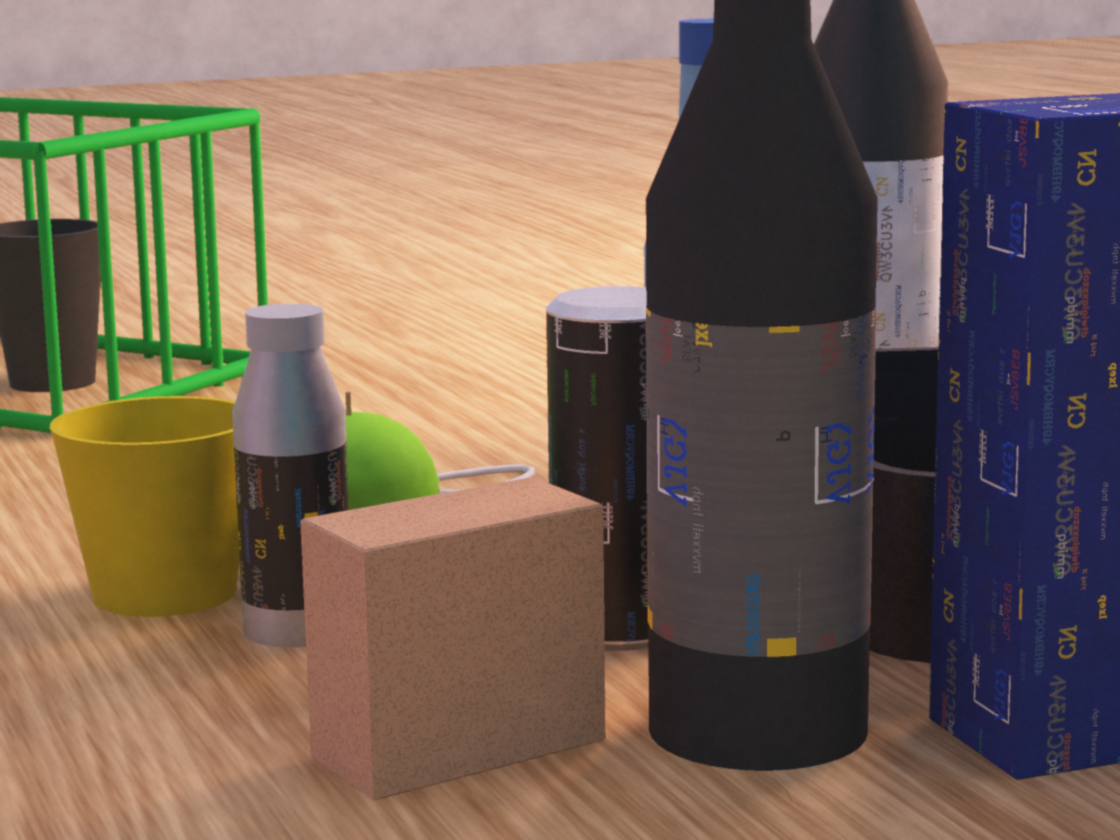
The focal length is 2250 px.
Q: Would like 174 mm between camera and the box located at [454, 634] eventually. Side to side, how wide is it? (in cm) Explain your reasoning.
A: Depth ≈ 75.4 cm
Endpoints: (307, 644), (604, 631)
Span in pixels = sqrt((604 - 307)^2 + (644 - 631)^2) = 297 px
Physical span = depth * span in pixels / focal length = 75.4 * 297 / 2250 = 10.0 cm
